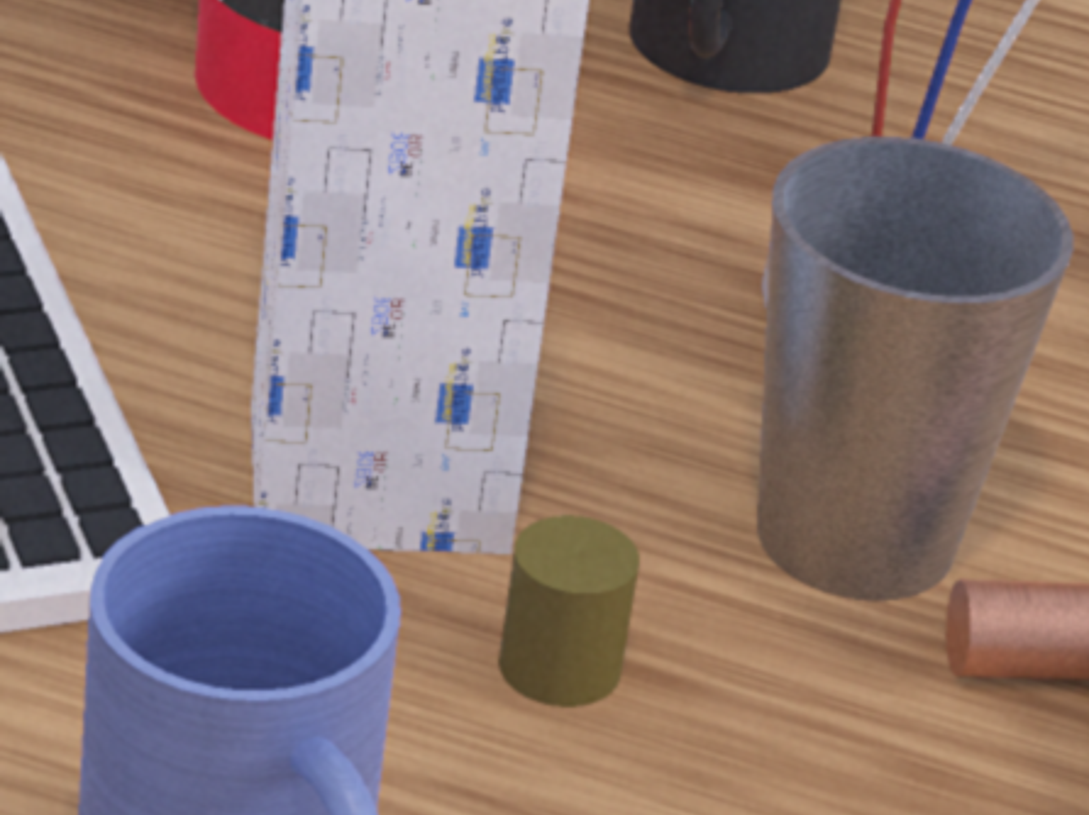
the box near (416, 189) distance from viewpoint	902 millimetres
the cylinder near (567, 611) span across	32 millimetres
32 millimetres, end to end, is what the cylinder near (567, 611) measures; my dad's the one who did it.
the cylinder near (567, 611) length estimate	32 millimetres
